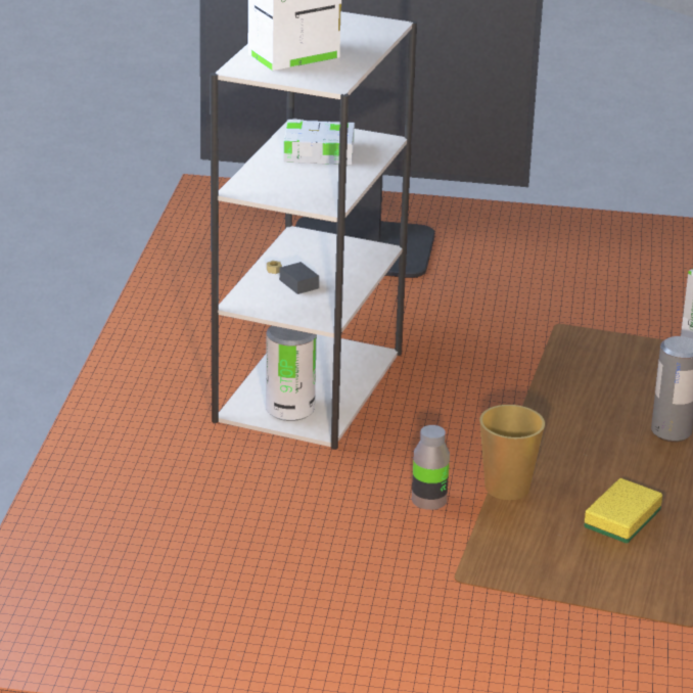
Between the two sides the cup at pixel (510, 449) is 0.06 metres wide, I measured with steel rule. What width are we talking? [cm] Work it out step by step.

Actual span ≈ 6.0 cm (from the question)
There's nothing to calculate: the width is 6.0 cm.
